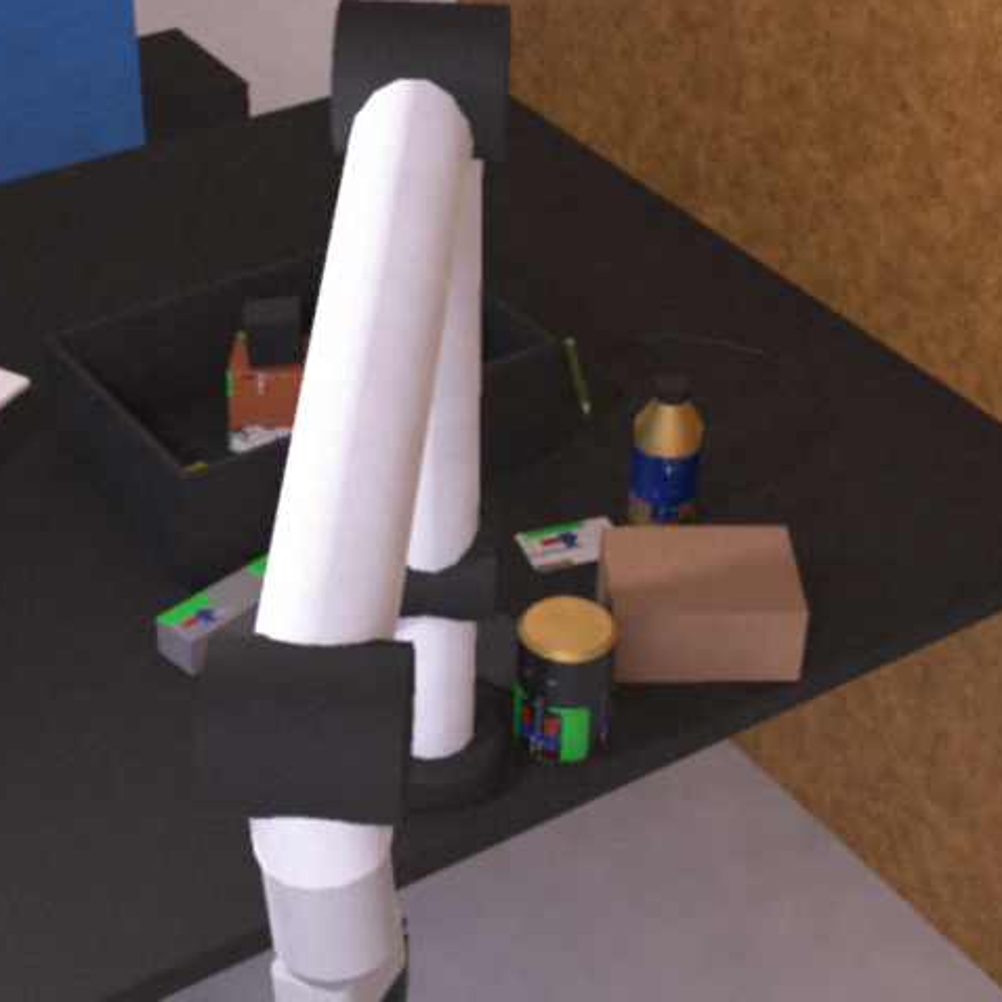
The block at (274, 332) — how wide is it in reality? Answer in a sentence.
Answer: That'd be about 0.05 m.
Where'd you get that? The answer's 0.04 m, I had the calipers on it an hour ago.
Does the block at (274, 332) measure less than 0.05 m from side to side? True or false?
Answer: true
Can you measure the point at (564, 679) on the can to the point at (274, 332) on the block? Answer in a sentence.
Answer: It comes to 0.39 m.
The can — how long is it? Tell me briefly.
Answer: 0.1 m end to end.
